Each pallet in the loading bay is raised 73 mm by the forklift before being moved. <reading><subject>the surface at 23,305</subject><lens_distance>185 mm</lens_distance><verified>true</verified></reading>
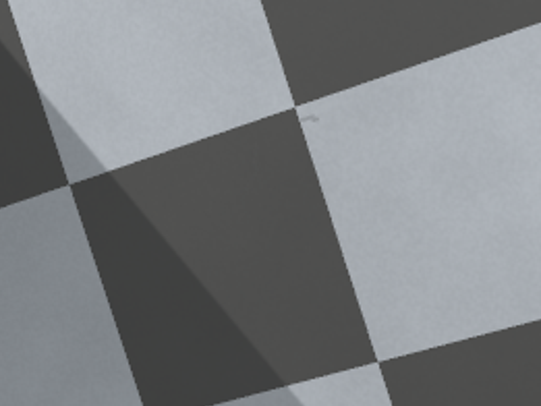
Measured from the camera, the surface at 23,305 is 185 mm away.
